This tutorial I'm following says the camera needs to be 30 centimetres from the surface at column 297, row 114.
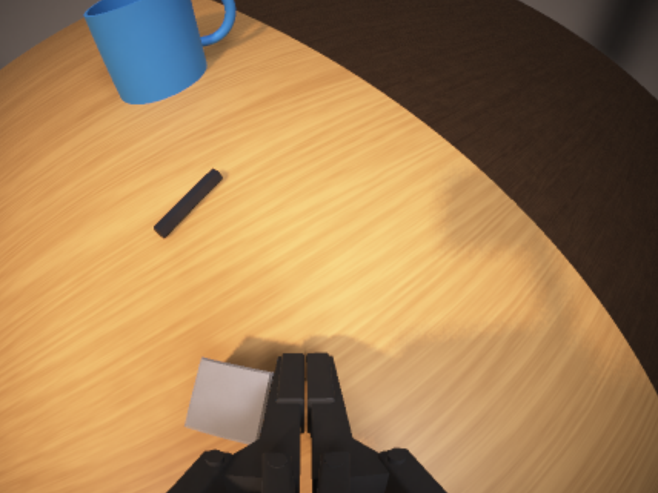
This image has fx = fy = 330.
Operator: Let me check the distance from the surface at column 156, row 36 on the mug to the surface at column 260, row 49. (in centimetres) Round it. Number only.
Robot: 11
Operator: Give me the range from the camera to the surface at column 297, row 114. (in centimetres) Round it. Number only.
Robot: 21
